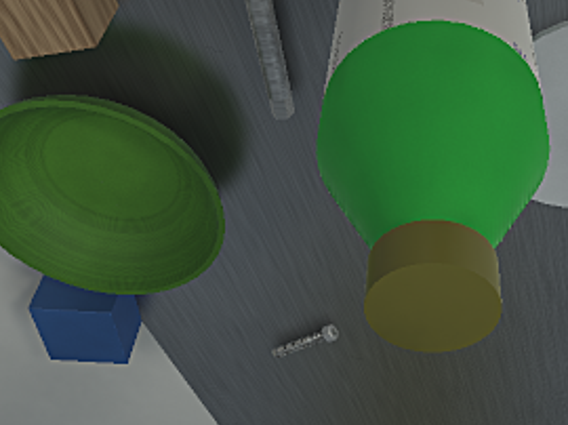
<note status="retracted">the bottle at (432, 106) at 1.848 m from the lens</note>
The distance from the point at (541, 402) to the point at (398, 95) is 0.354 m.
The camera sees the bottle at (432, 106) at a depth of 0.179 m.
